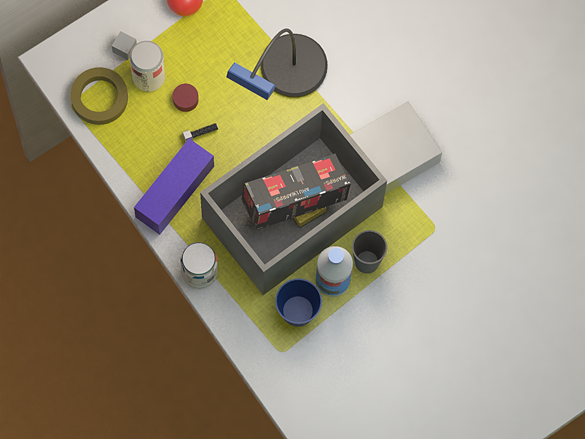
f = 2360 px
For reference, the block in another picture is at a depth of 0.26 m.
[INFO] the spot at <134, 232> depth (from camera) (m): 5.57
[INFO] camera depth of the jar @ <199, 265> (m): 4.56
